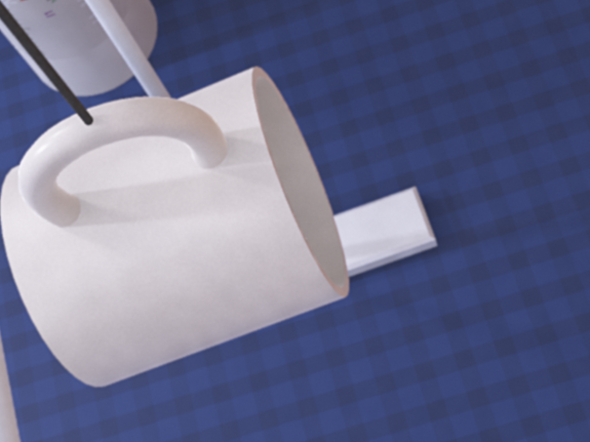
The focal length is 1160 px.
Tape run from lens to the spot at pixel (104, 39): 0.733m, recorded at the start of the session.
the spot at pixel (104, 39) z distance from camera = 0.733m
